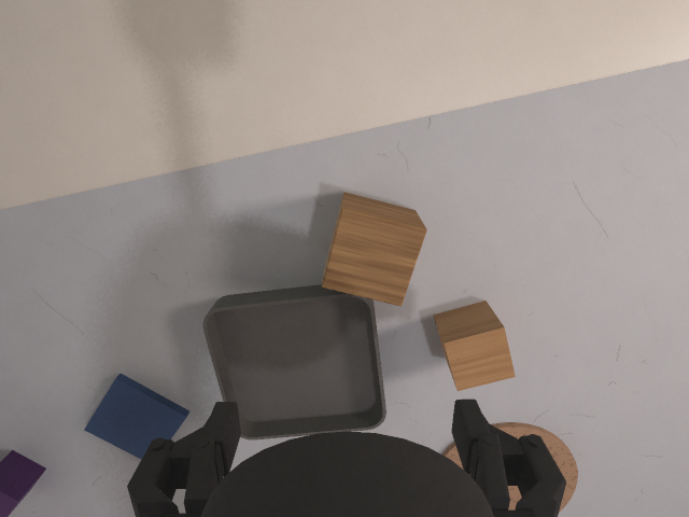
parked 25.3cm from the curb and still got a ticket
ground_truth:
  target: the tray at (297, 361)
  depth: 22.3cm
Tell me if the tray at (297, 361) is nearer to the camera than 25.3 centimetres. yep
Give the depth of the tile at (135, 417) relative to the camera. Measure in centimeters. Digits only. 23.6
